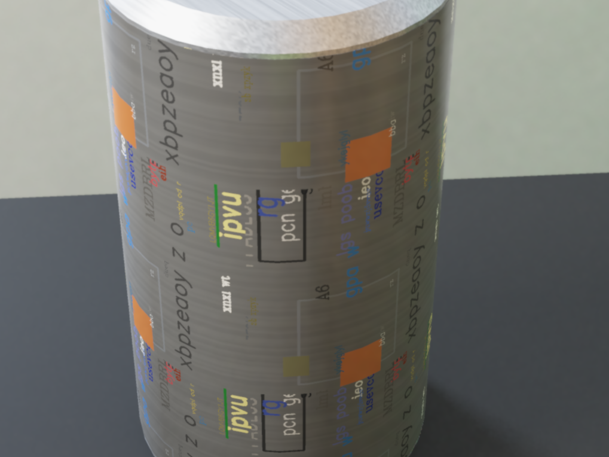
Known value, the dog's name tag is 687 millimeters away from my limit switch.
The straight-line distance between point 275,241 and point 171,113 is 30 millimeters.
